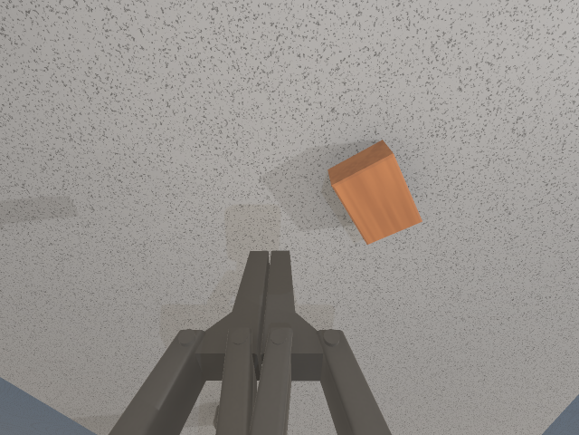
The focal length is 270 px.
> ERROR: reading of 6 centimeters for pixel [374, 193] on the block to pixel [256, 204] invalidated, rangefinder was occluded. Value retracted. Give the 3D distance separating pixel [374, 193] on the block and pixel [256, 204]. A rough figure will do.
roughly 8 centimeters
